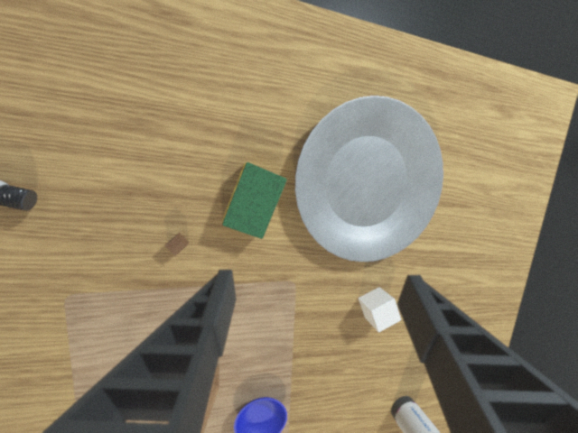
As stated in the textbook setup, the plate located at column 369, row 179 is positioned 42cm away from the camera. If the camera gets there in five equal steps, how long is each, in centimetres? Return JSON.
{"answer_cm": 8.4}

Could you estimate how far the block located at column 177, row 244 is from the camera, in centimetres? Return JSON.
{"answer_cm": 35.1}

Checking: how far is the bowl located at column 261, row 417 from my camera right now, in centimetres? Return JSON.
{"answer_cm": 45.1}

